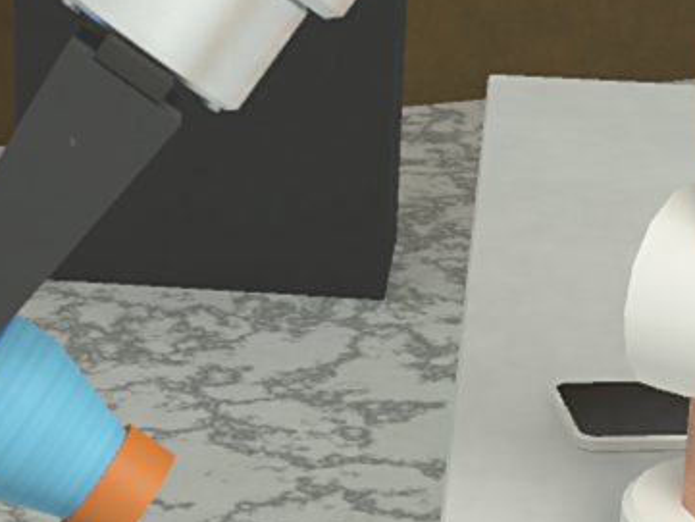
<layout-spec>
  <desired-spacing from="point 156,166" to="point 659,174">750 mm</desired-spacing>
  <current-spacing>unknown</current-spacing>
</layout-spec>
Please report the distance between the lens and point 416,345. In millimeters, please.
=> roughly 3542 mm
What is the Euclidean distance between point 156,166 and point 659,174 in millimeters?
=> roughly 2162 mm
